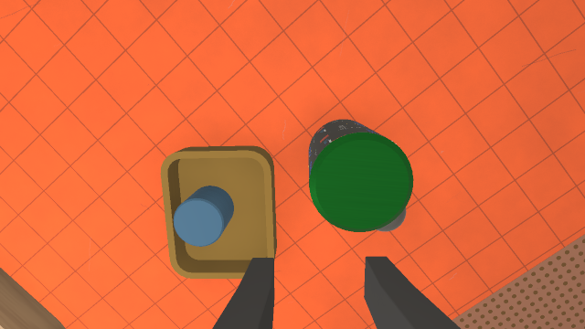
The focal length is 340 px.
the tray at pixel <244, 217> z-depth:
34.5 centimeters.
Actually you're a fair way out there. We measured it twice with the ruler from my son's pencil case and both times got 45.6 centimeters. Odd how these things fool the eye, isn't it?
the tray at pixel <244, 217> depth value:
45.6 centimeters.
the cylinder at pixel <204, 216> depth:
39.5 centimeters.
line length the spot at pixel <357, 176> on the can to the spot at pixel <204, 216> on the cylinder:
20.3 centimeters.
